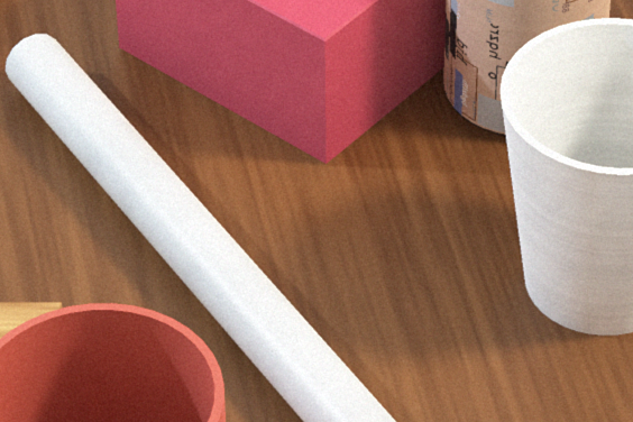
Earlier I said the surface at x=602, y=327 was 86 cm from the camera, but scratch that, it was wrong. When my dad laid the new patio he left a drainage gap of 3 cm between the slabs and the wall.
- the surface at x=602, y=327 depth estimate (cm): 106
